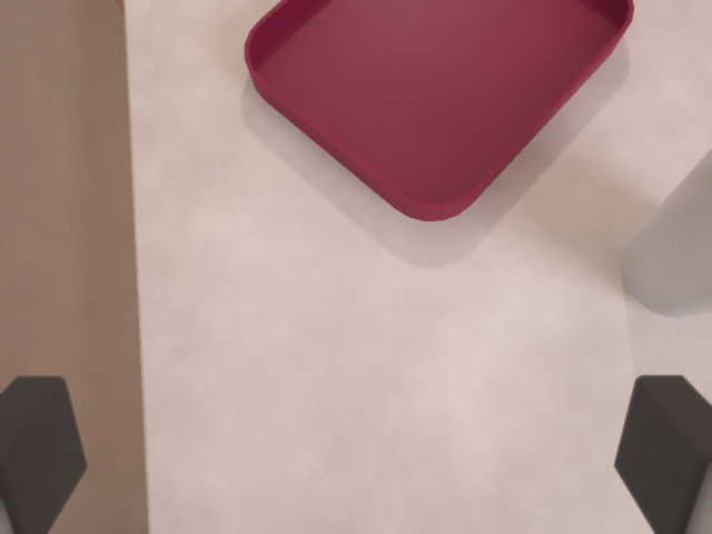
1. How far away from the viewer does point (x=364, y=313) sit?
~25.2 cm
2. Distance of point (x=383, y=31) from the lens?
~29.2 cm
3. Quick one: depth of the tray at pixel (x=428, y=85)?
~28.1 cm
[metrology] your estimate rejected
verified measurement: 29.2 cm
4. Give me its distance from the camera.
29.2 cm
